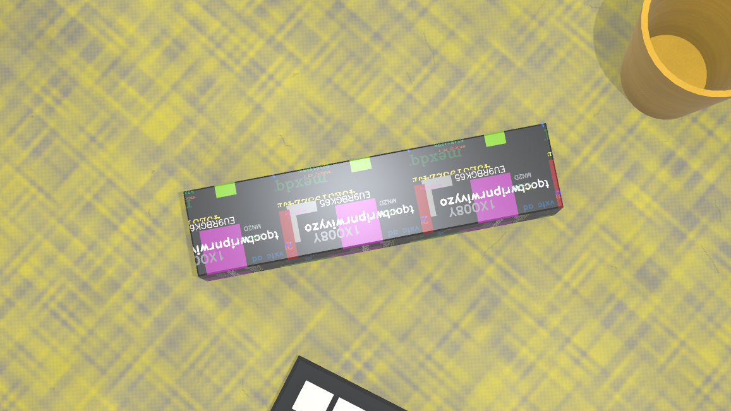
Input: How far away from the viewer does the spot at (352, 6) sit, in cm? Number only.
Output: 74
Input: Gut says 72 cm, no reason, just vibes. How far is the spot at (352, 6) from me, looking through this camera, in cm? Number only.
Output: 74
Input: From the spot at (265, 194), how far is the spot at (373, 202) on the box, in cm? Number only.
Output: 5.5
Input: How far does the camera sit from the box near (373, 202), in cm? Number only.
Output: 68.8
